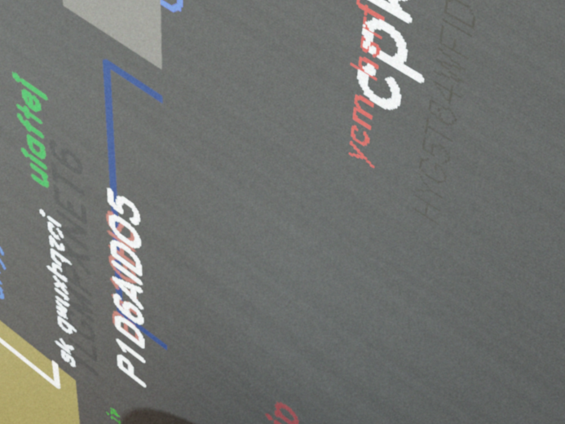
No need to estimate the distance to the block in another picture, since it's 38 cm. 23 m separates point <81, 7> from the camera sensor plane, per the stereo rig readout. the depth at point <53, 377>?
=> 32.1 cm
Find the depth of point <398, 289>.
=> 21.8 cm
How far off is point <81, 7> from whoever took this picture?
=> It looks closer to 23 cm, so I'd double-check that 23 m.
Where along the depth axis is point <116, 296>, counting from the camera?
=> 27.9 cm
